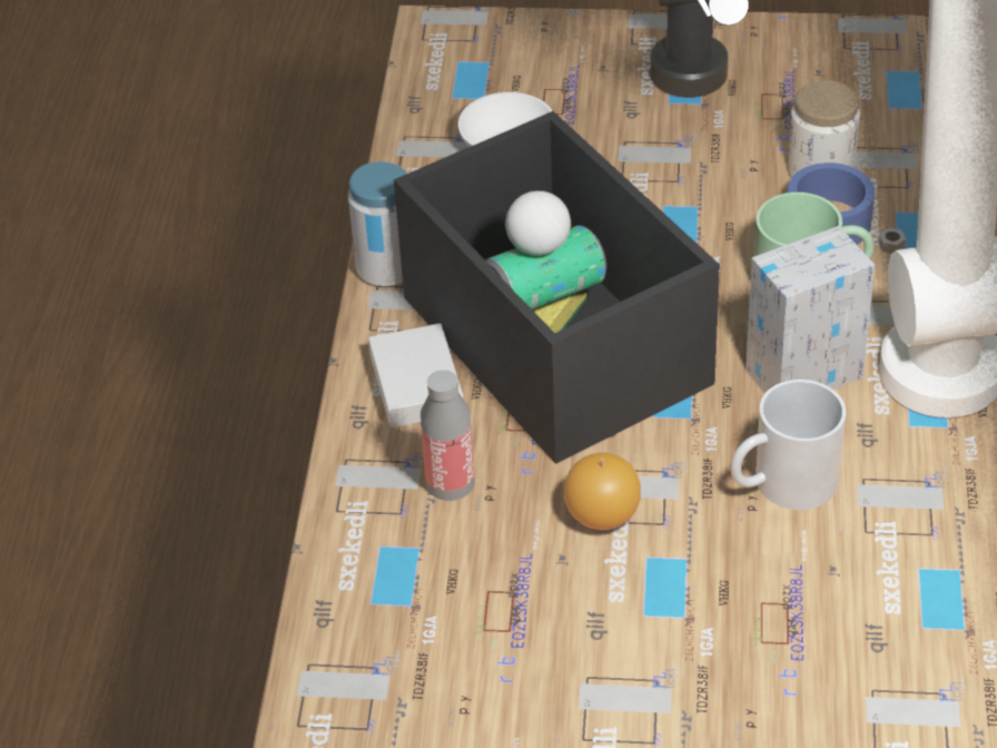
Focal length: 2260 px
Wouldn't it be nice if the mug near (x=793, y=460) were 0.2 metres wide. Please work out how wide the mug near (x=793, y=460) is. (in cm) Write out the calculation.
Depth ≈ 219.4 cm
Opposite edges: (759, 424), (841, 465)
Apparent size = √((841 - 759)² + (465 - 424)²) = 92 px
Real size = depth · apparent size / focal length = 219.4 · 92 / 2260 = 8.9 cm
